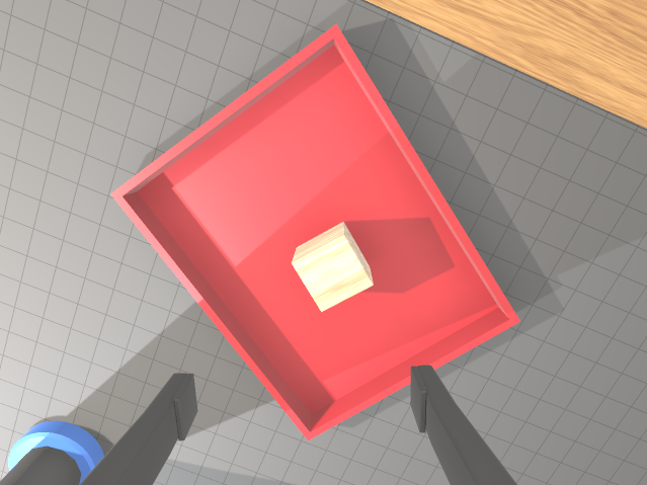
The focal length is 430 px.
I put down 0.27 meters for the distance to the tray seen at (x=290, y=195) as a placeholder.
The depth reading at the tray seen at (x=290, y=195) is 0.371 meters.
